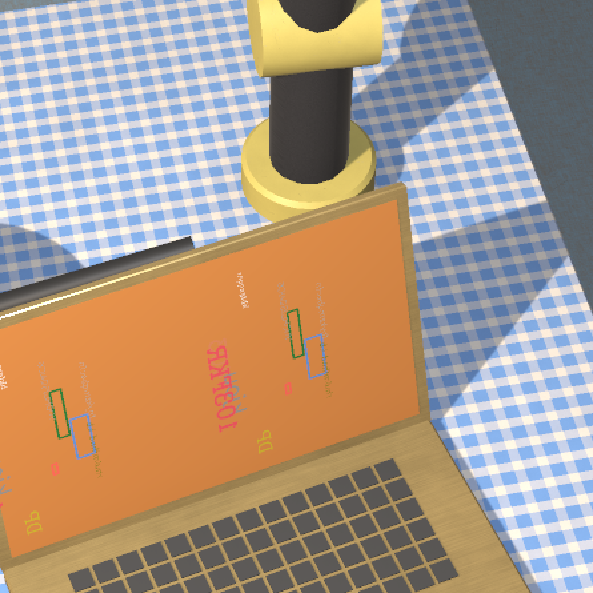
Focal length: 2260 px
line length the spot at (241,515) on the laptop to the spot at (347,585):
0.1 m.
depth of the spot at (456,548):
1.69 m.
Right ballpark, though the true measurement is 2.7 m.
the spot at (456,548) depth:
2.7 m.
